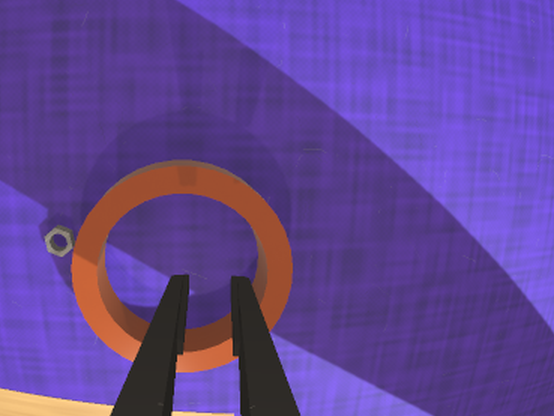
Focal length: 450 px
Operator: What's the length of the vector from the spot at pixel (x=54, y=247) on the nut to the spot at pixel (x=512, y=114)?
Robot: Between the spot at pixel (x=54, y=247) on the nut and the spot at pixel (x=512, y=114), the distance is 26.3 cm.
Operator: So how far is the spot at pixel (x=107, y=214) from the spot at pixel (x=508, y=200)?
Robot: The distance from the spot at pixel (x=107, y=214) to the spot at pixel (x=508, y=200) is 22.6 cm.
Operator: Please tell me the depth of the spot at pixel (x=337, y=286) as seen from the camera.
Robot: The spot at pixel (x=337, y=286) has a depth from the camera of 23.8 cm.
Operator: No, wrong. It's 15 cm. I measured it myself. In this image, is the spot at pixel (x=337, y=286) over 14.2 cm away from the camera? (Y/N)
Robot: Y
